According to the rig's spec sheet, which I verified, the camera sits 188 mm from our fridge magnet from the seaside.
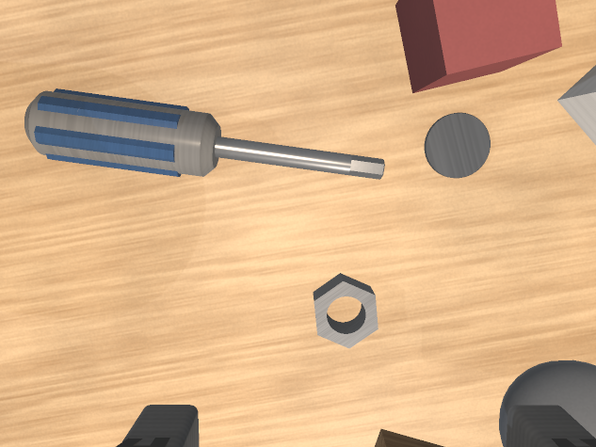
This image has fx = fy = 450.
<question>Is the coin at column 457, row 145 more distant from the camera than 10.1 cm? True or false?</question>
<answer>True.</answer>
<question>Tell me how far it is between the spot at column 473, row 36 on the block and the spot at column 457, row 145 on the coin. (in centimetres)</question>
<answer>4.1 cm.</answer>
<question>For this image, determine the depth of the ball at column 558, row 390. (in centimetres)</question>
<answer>12.7 cm.</answer>
